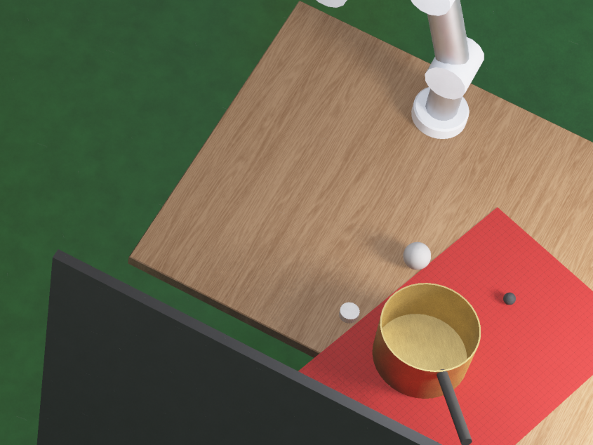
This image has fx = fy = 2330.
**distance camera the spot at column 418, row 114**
about 4.93 m

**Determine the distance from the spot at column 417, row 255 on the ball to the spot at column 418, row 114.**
about 0.37 m

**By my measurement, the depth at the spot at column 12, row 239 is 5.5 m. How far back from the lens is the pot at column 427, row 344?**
about 4.66 m

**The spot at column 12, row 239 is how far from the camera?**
5.5 m

